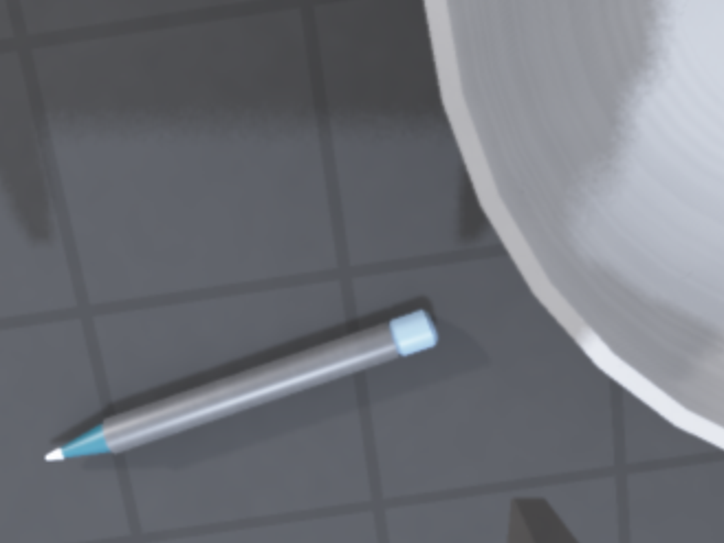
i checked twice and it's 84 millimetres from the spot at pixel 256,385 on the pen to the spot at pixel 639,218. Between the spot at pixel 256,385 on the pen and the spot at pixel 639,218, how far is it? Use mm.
The segment joining the spot at pixel 256,385 on the pen and the spot at pixel 639,218 has a length of 84 millimetres.
